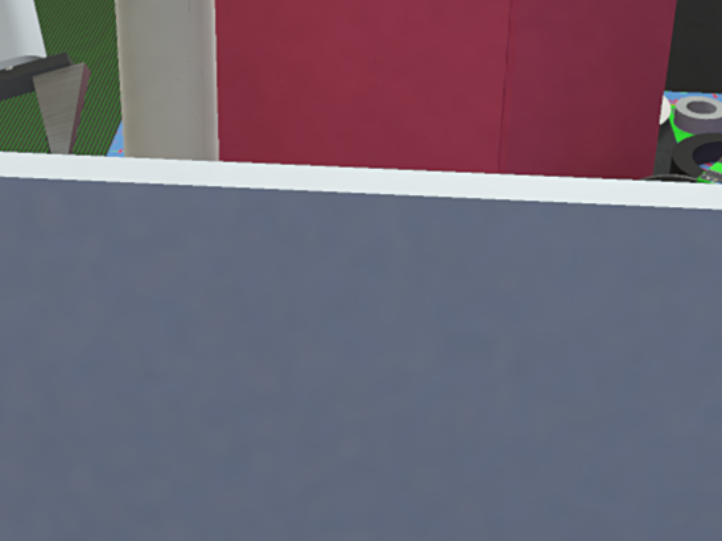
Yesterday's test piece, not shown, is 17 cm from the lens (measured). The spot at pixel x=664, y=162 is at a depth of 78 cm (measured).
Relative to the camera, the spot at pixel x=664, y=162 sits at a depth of 78 cm.
